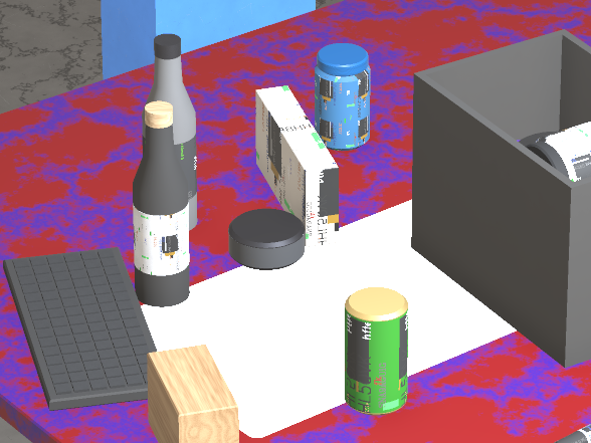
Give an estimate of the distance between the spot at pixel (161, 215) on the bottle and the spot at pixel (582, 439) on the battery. Straight line: 0.54 m.
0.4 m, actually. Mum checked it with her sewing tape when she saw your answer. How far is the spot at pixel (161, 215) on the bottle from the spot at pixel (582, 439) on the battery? It comes to 0.4 m.
